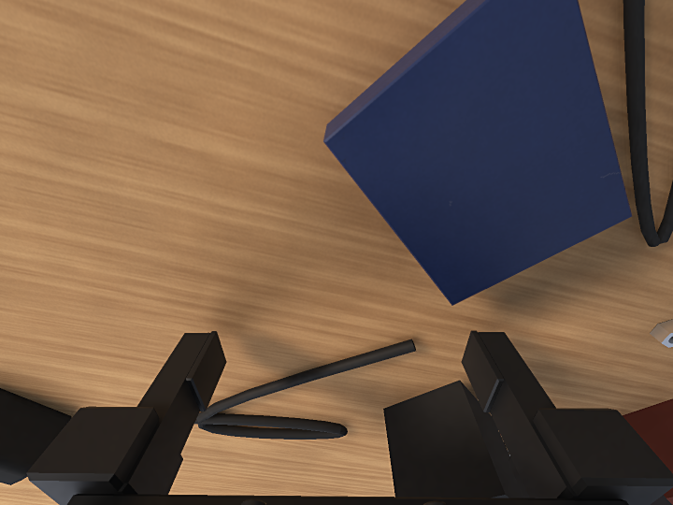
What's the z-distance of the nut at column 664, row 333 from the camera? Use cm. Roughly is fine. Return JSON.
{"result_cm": 11}
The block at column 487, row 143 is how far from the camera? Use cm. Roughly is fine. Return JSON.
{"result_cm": 5}
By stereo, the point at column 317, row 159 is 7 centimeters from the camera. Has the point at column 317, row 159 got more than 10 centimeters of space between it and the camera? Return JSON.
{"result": false}
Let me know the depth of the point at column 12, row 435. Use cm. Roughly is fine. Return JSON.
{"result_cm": 12}
